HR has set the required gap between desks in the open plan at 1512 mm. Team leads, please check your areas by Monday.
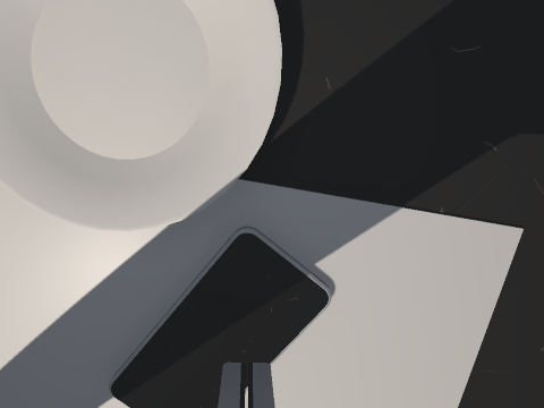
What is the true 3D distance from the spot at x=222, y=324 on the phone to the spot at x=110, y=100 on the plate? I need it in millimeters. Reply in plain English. About 144 mm apart.
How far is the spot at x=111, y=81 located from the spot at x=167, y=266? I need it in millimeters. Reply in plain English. About 110 mm, straight-line.
